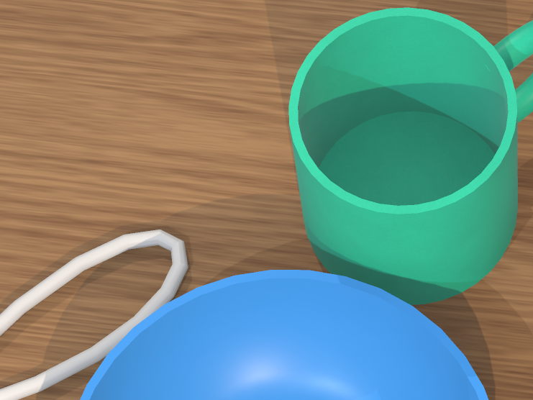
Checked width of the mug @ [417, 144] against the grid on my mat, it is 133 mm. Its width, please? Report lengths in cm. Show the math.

True size = 13.3 cm, as given
Answer: 13.3 cm
